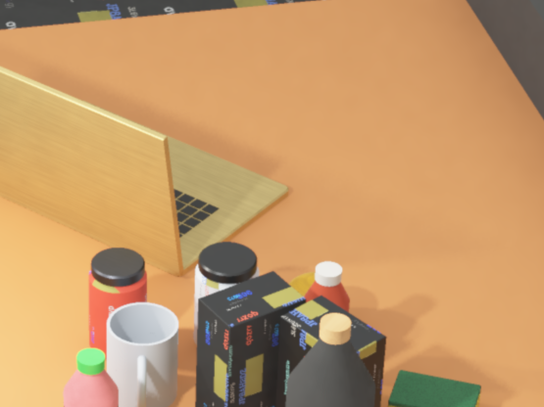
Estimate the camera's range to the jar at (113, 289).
2.68 meters
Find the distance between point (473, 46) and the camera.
3.38 meters
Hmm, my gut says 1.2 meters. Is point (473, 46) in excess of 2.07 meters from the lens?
yes
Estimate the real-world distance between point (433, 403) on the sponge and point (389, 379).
0.1 meters
